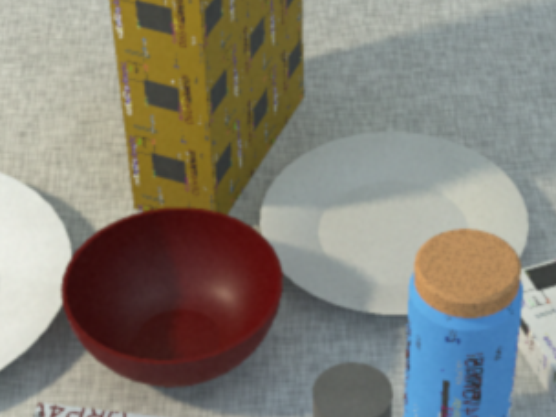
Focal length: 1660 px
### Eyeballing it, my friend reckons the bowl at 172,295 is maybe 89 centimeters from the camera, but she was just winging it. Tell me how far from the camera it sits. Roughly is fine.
~108 centimeters

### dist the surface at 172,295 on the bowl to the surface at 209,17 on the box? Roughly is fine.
~18 centimeters

